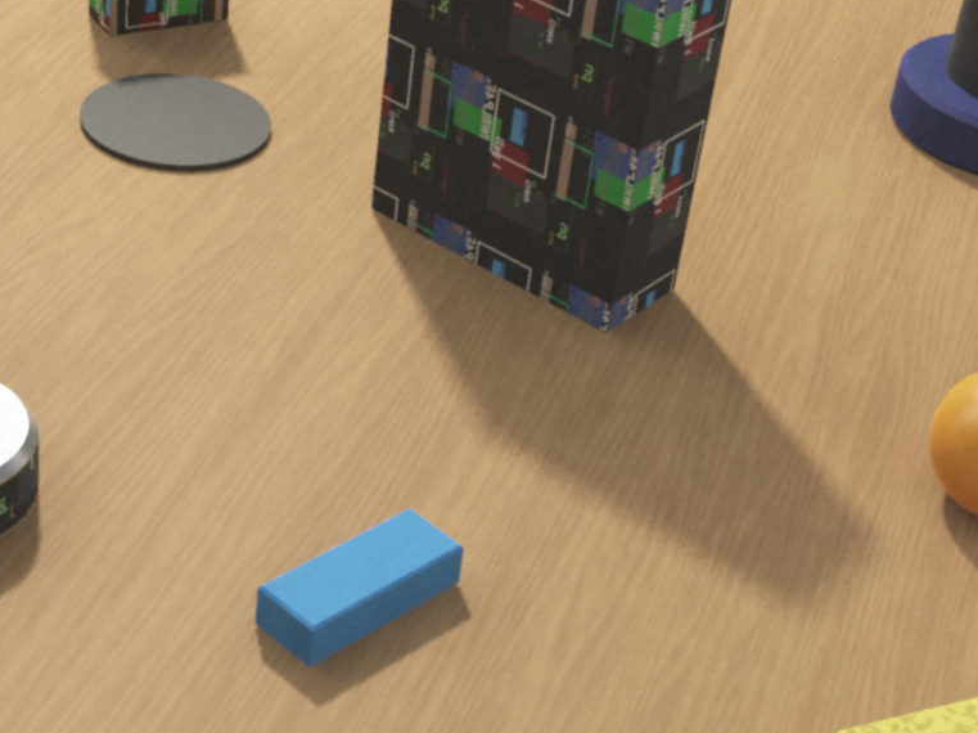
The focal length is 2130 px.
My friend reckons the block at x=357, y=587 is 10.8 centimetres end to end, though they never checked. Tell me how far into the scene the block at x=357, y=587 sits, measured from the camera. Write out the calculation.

Physical size ≈ 8.1 cm
Edges: (270, 635), (446, 535)
Apparent size = sqrt((446 - 270)^2 + (635 - 535)^2) = 202 px
Depth = focal length * physical size / apparent size = 2130 * 8.1 / 202 = 85.4 cm
